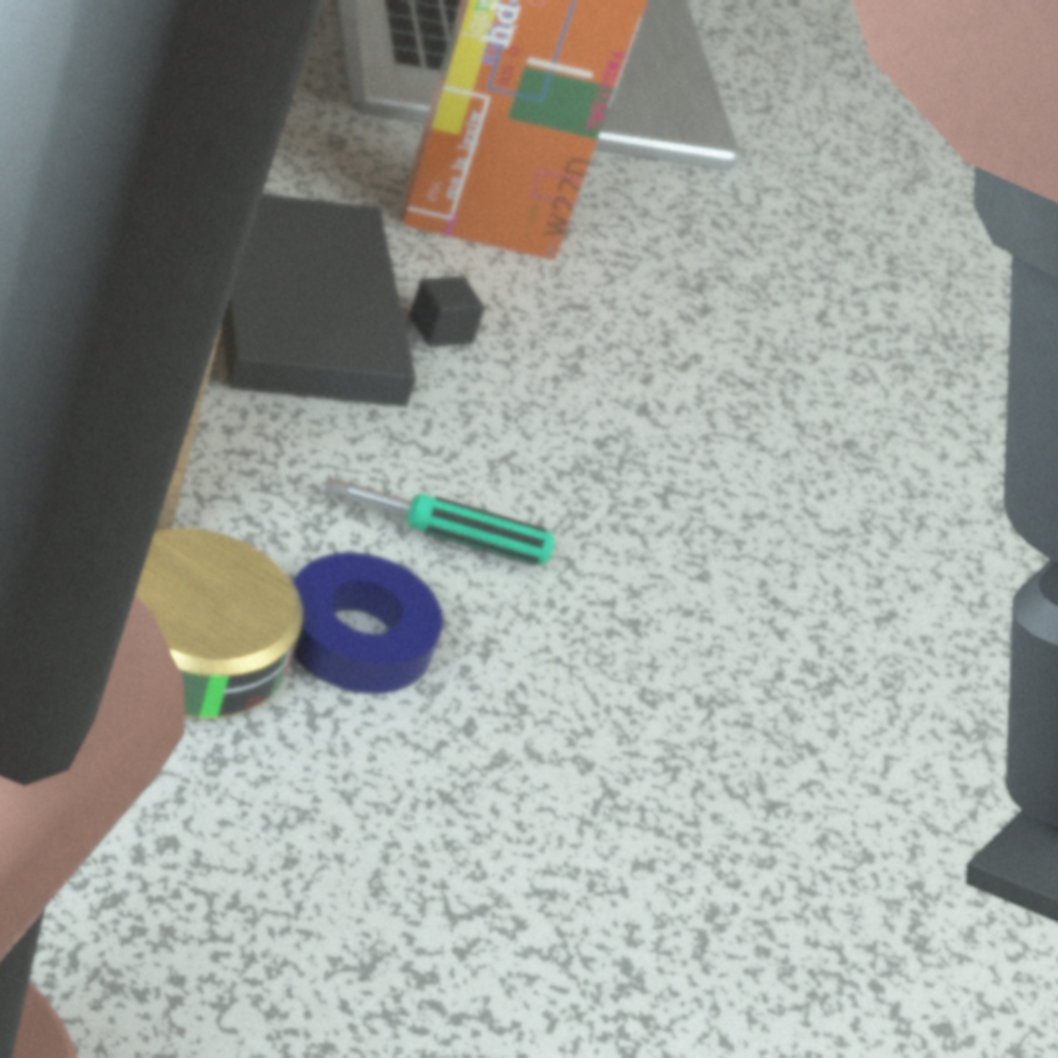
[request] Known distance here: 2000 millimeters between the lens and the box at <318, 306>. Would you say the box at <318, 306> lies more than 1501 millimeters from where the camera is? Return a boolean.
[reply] True
